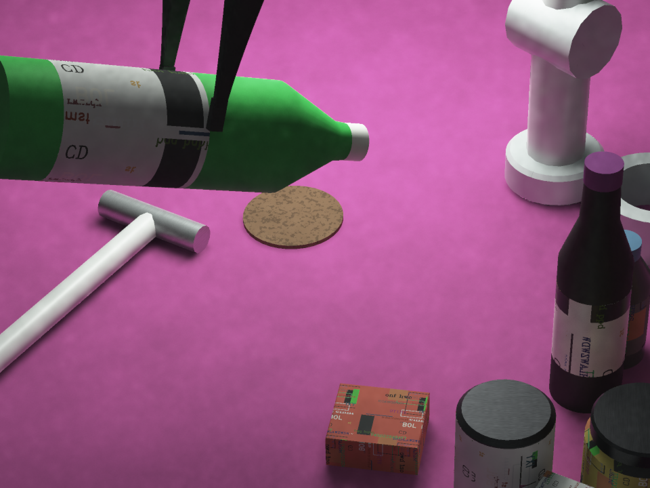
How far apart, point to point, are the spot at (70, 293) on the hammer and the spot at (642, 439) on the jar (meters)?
roughly 0.54 metres
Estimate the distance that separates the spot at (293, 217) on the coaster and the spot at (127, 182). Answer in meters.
roughly 0.39 metres
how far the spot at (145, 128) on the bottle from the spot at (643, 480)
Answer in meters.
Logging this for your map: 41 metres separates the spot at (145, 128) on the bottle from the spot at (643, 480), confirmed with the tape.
It looks closer to 0.44 metres, so I'd double-check that 41 metres.
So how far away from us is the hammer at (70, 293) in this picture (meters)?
roughly 1.61 metres
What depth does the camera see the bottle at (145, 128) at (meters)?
roughly 1.32 metres
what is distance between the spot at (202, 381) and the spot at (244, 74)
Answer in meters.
roughly 0.48 metres
